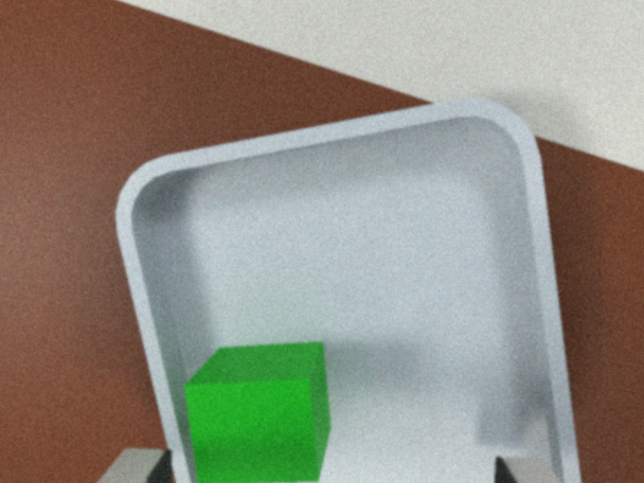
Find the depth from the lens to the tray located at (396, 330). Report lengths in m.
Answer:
0.195m
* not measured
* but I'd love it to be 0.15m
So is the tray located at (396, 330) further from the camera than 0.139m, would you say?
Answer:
yes
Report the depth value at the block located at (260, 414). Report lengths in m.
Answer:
0.167m
